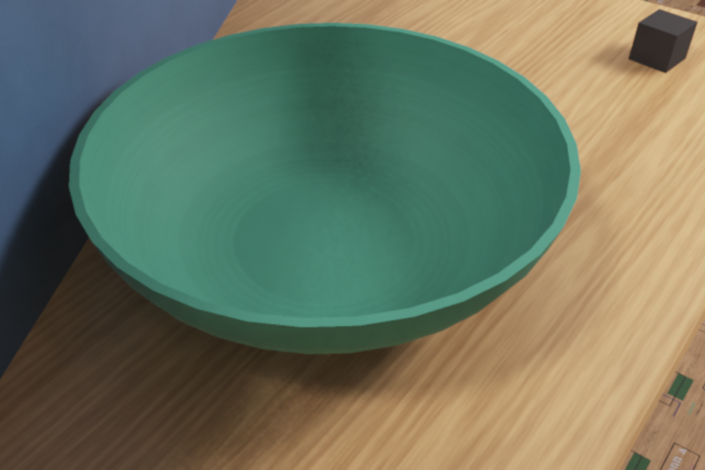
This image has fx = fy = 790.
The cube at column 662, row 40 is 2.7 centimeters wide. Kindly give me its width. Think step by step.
Physical size ≈ 2.7 cm (given)
So the width is 2.7 cm.
